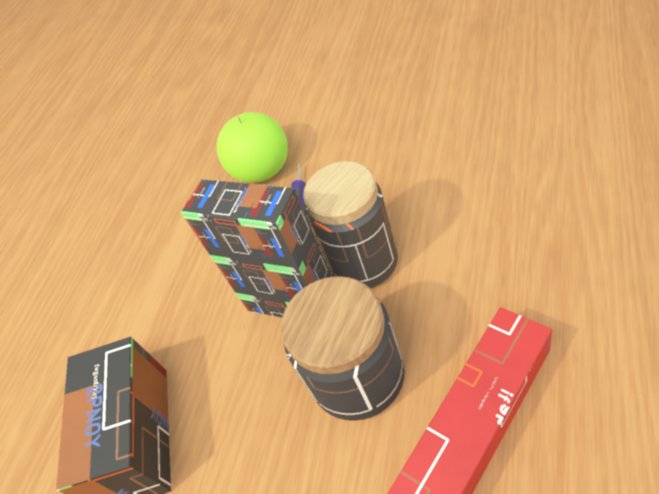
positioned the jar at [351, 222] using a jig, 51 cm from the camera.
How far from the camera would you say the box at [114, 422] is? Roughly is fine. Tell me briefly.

48 cm from the camera.

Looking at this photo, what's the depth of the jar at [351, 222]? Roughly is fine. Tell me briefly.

It's 51 cm away.

